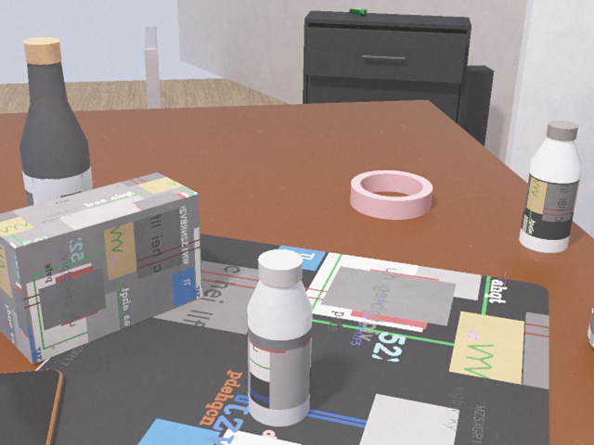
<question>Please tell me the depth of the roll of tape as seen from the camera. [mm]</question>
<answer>approx. 885 mm</answer>
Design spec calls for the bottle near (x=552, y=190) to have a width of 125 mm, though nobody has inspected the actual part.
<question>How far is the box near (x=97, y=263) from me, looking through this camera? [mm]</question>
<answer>approx. 628 mm</answer>
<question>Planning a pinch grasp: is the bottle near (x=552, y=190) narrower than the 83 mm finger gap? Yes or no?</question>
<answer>yes</answer>
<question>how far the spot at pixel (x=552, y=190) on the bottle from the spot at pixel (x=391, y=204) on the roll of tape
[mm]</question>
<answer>approx. 181 mm</answer>
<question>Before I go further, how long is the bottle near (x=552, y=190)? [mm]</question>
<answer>approx. 140 mm</answer>
